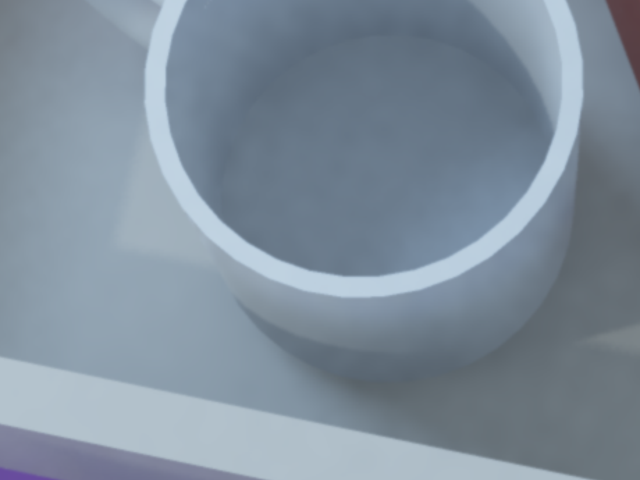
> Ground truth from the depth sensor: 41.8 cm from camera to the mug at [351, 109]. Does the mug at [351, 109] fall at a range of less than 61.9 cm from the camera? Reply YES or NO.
YES.
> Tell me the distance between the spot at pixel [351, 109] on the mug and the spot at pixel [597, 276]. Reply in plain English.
4.8 cm
